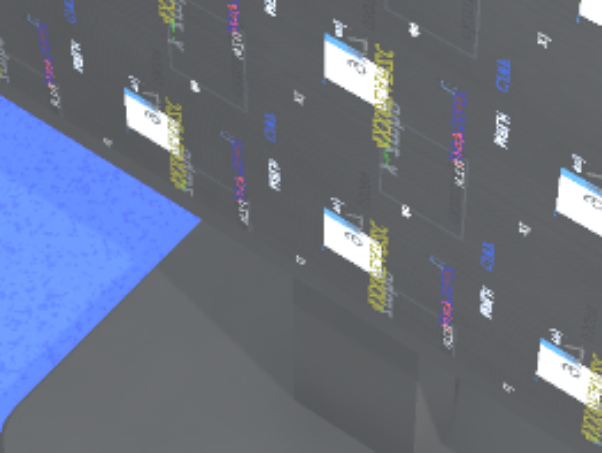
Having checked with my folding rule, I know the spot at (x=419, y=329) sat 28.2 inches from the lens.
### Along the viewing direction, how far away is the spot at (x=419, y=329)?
28.2 inches

